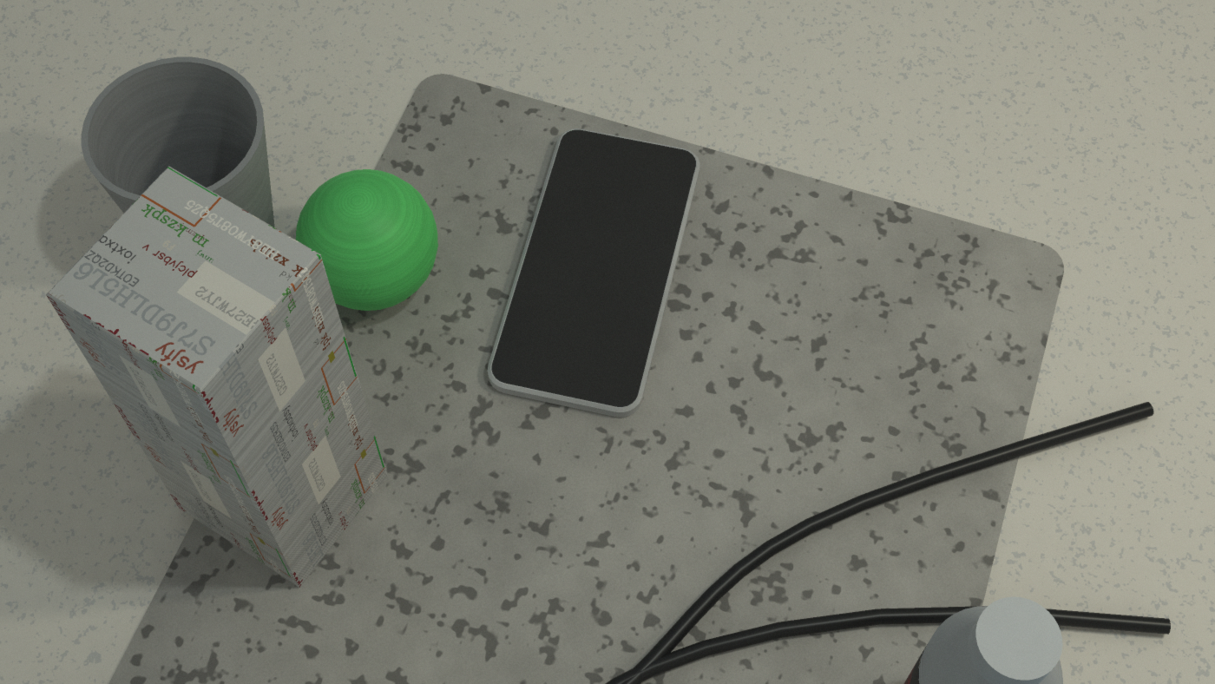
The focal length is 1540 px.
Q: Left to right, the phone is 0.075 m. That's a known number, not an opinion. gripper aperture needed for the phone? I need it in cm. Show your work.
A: Real span = 7.5 cm (as stated)
So the width is 7.5 cm.
